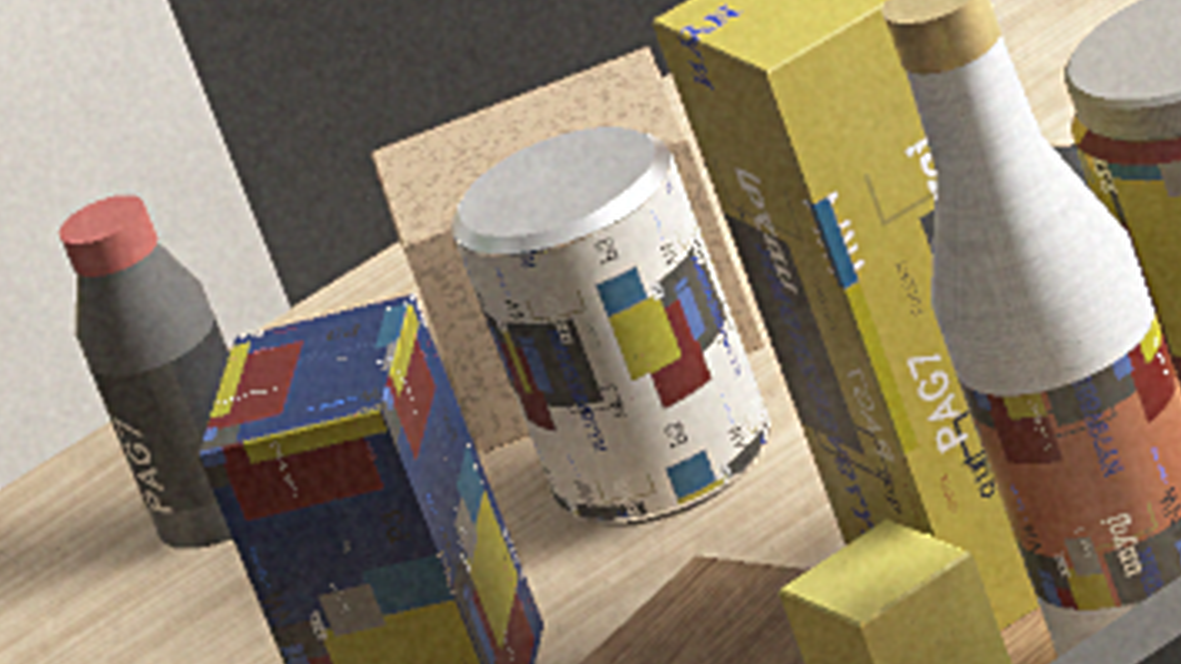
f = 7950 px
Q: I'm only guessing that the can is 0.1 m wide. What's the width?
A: 0.07 m
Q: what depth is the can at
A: 2.51 m
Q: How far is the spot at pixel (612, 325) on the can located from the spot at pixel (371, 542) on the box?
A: 0.14 m
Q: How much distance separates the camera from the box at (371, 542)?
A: 2.42 m
